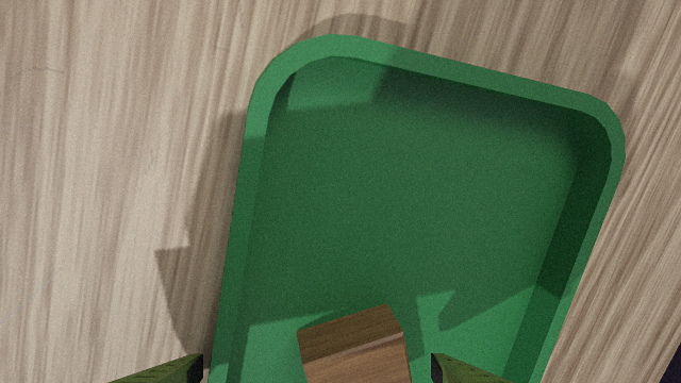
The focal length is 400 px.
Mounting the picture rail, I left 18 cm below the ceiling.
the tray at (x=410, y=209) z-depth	16.4 cm.
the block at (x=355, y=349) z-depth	15.2 cm.
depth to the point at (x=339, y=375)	15.3 cm.
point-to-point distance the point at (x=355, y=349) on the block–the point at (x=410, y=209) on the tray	5.8 cm.
